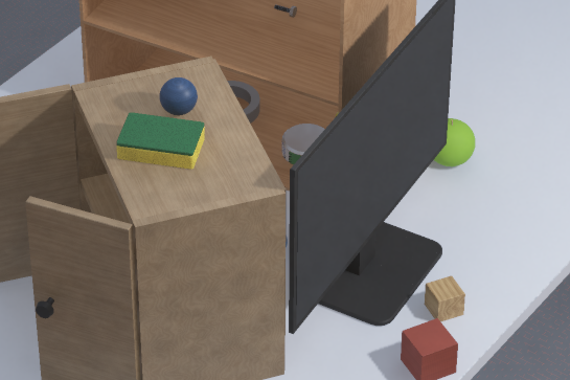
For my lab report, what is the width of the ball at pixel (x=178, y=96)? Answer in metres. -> 0.06
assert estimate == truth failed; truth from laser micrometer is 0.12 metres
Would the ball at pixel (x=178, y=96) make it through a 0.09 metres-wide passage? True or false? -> false
